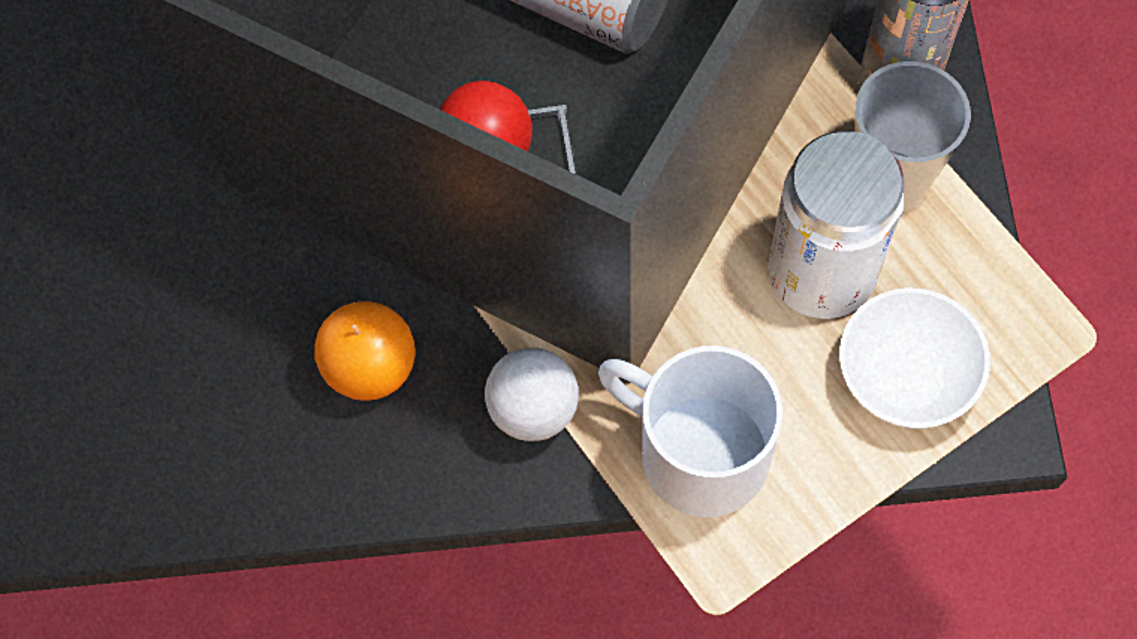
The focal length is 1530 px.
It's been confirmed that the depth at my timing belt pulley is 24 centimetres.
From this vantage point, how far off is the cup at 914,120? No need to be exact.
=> 98 centimetres
